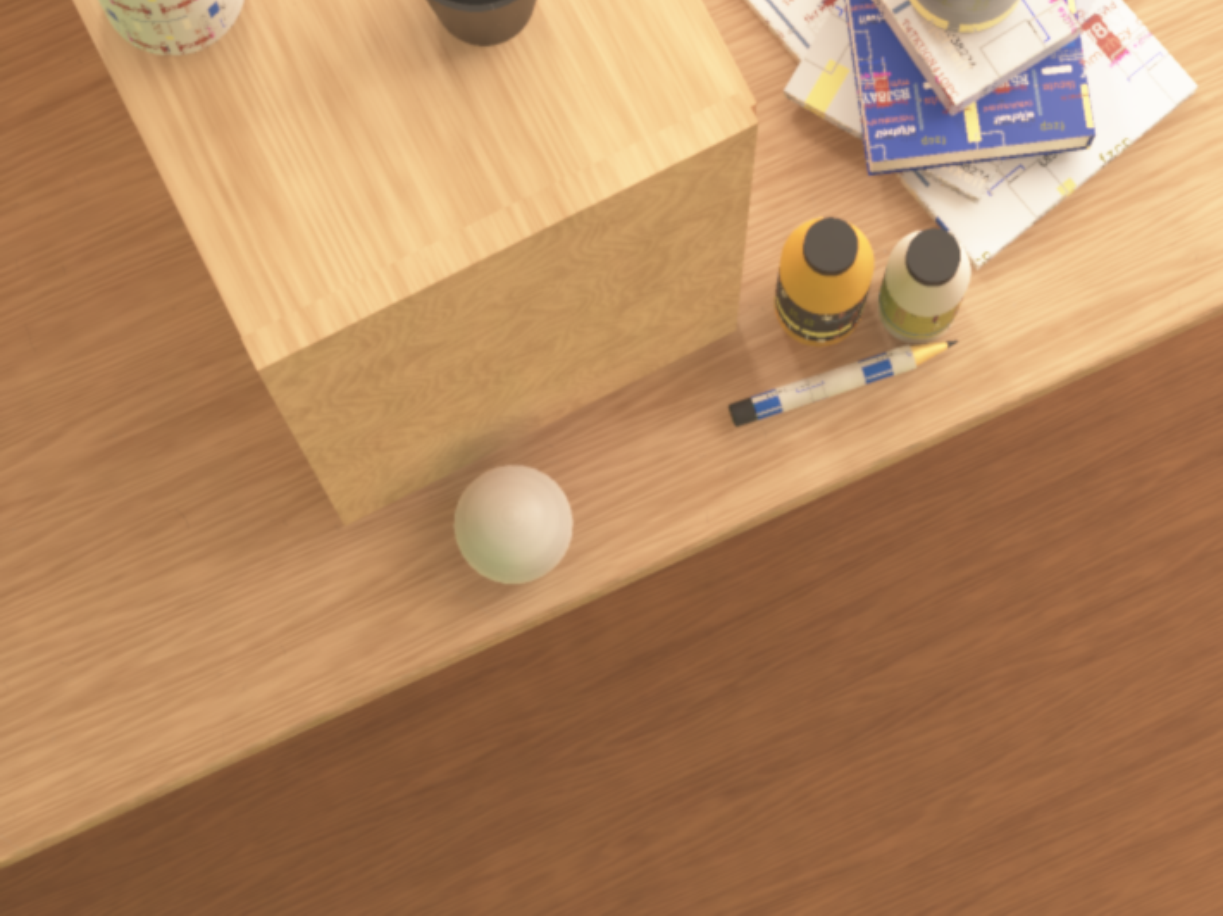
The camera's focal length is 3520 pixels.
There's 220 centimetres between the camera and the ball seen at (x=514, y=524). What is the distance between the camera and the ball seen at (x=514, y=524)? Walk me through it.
Distance from the camera ≈ 220.0 cm (given)
There's nothing to calculate: the depth is 220.0 cm.
